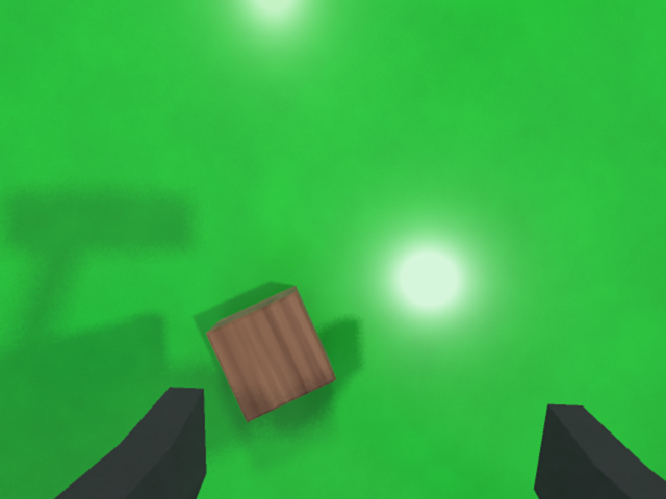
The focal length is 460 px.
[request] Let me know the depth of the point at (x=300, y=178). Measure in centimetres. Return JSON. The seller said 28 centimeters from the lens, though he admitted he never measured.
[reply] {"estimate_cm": 21.2}
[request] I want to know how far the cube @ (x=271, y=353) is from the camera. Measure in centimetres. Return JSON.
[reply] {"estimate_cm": 17.3}
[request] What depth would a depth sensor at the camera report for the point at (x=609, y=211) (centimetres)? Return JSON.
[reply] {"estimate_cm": 22.5}
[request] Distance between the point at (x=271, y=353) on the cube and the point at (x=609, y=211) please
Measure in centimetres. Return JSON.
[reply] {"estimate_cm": 17.6}
